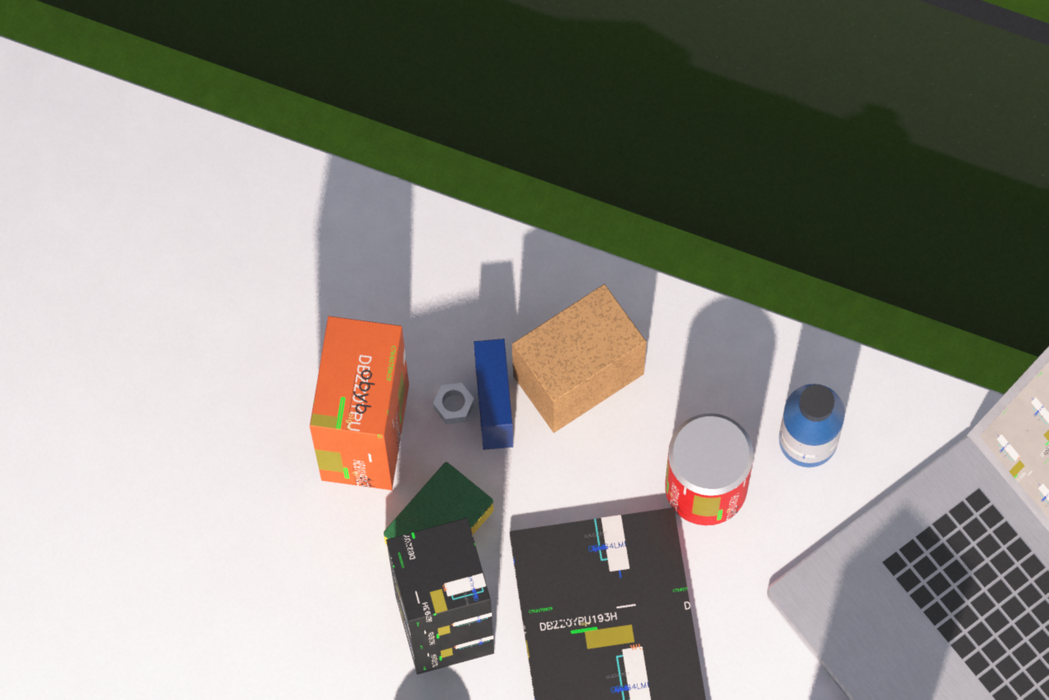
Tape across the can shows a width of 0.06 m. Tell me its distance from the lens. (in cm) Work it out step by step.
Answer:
Physical size = 6.0 cm (as stated)
Edges: (667, 463), (750, 475)
Size in pixels = sqrt((750 - 667)^2 + (475 - 463)^2) = 84 px
Focal length ≈ 3720 px
Distance from the camera = focal length * physical size / size in pixels = 3720 * 6.0 / 84 = 265.7 cm
